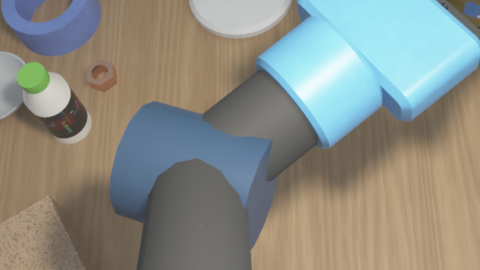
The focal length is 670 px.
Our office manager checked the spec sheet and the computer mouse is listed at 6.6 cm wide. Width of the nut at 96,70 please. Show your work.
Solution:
Depth ≈ 77.9 cm
Edges: (88, 84), (114, 67)
Span in pixels = √((114 - 88)² + (84 - 67)²) = 31 px
Real span = depth · span in pixels / focal length = 77.9 · 31 / 670 = 3.6 cm
